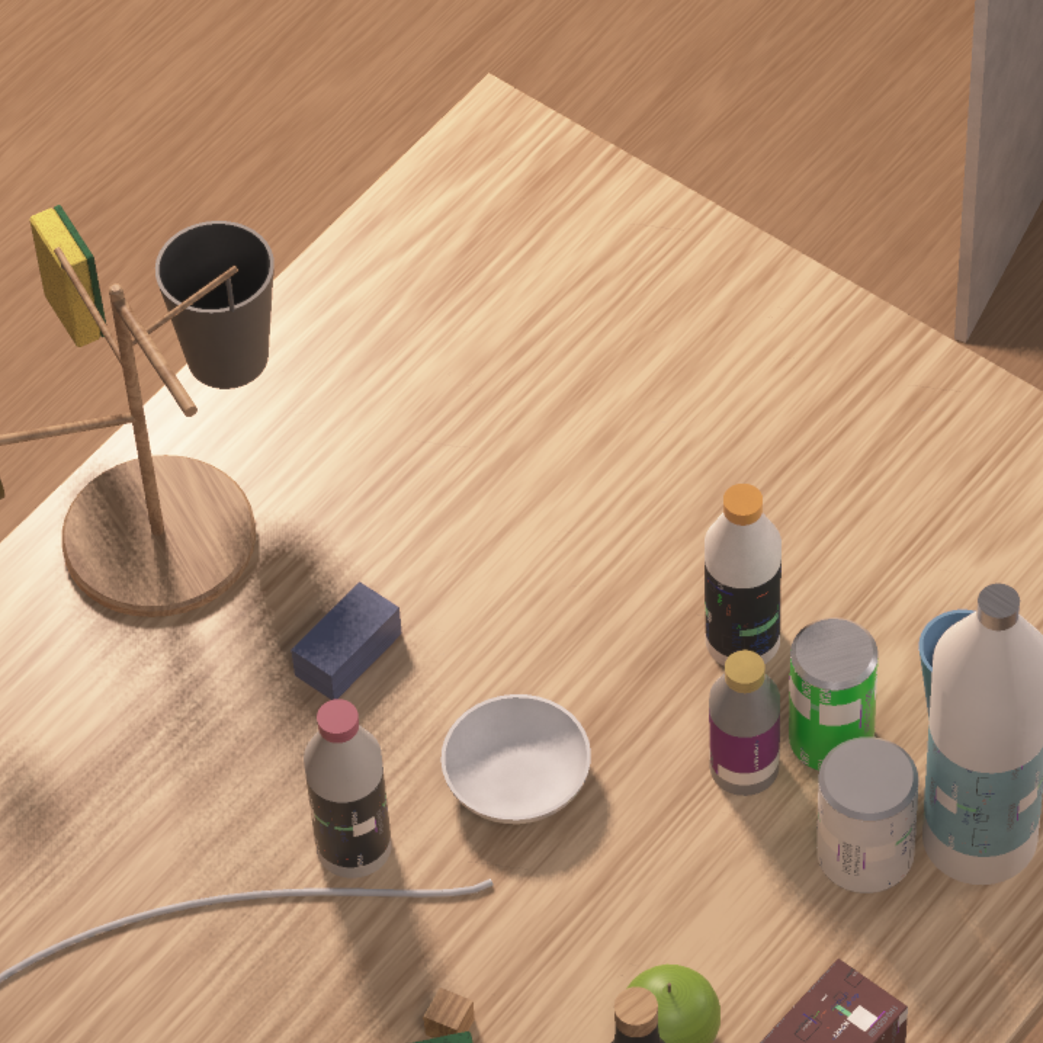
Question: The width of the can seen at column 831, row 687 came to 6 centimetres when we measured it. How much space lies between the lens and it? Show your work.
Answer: True size = 6.0 cm (from the question)
Endpoints: (791, 693), (875, 695)
Apparent size = √((875 − 791)² + (695 − 693)²) = 84 px
Focal length ≈ 4560 px
Distance = focal length × true size ÷ apparent size = 4560 × 6.0 ÷ 84 = 325.7 cm
